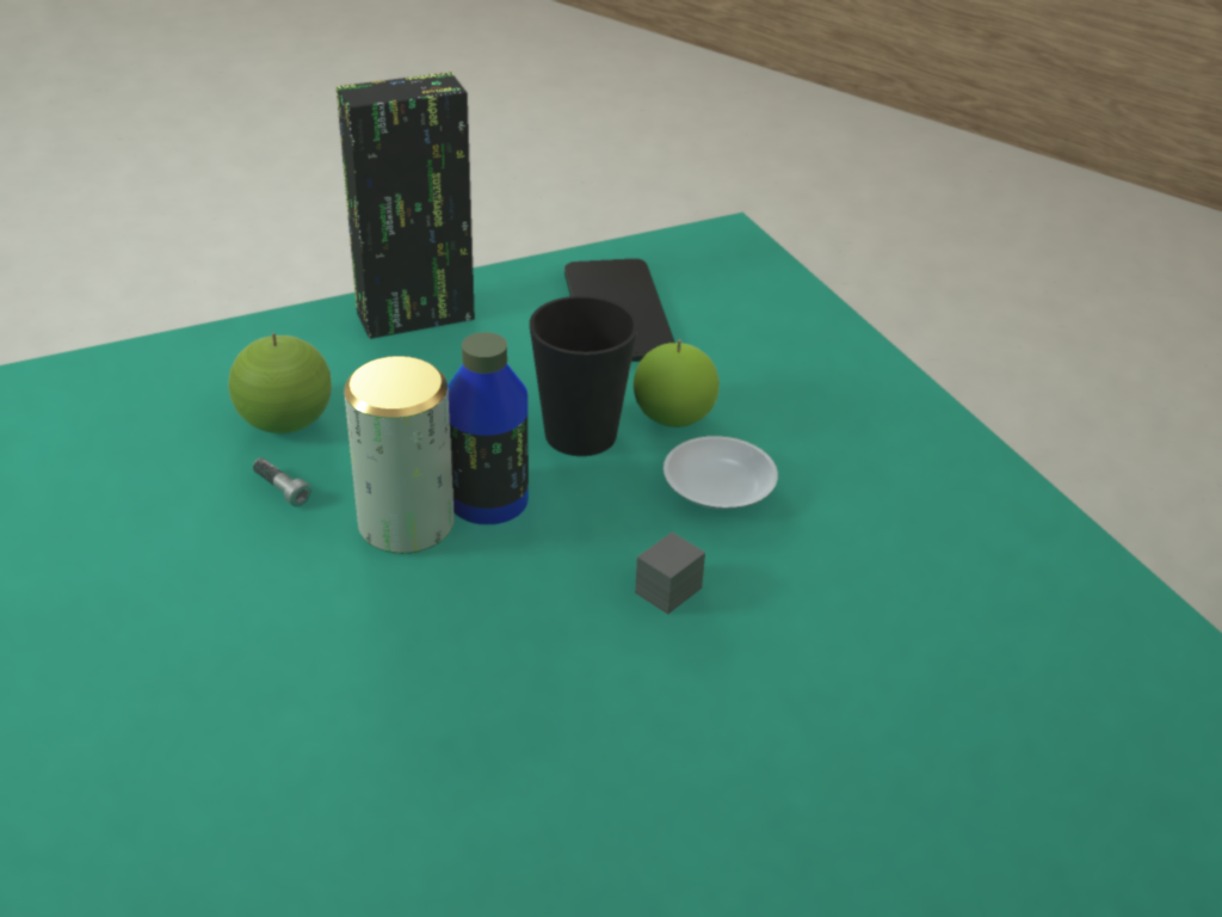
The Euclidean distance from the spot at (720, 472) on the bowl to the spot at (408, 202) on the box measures 0.327 m.
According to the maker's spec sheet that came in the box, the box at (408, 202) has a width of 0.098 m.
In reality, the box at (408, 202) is 0.098 m wide.
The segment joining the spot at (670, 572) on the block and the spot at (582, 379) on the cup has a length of 0.169 m.
